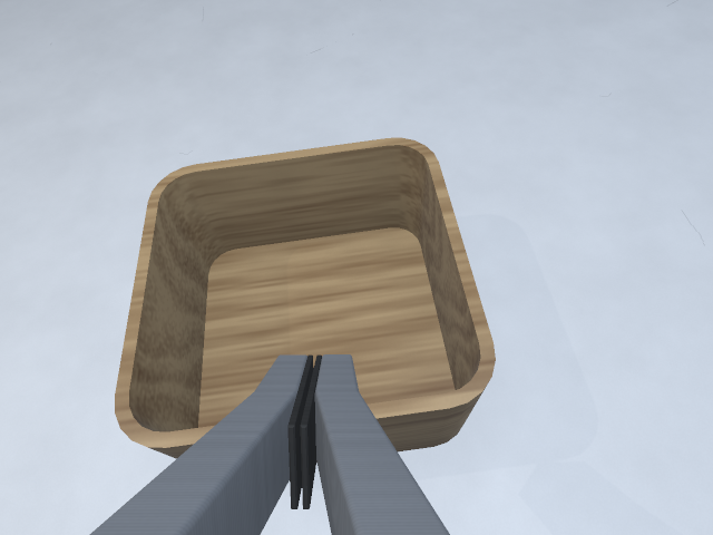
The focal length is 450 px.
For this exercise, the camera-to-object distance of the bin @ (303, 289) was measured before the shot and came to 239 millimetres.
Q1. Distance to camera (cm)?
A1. 23.9 cm.

